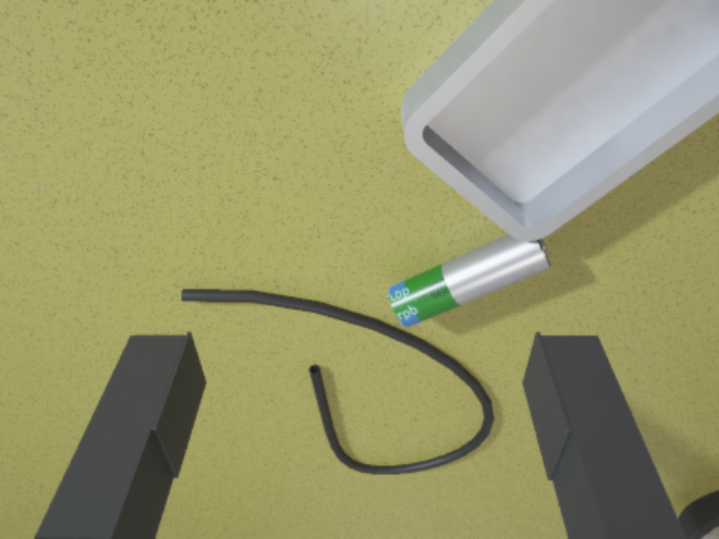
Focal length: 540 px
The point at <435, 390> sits 0.316 m from the camera.
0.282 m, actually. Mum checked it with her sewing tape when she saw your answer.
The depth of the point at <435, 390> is 0.282 m.
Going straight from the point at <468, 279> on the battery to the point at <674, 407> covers 0.168 m.
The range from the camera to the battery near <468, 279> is 0.208 m.
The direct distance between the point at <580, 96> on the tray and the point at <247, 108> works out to 0.109 m.
